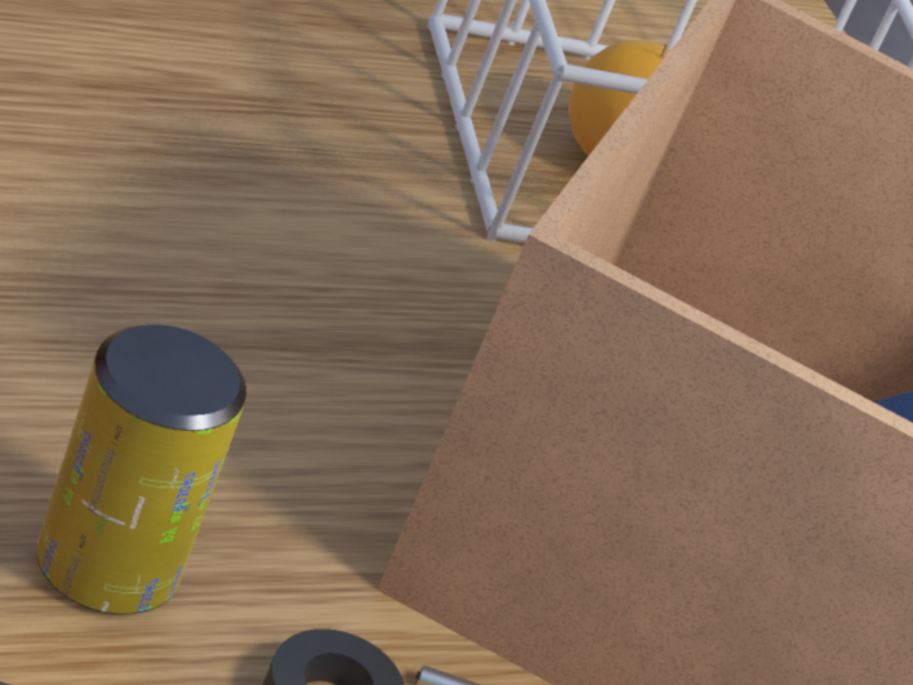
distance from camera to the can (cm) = 113
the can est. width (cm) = 6
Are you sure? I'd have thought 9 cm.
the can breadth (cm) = 6
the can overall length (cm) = 13
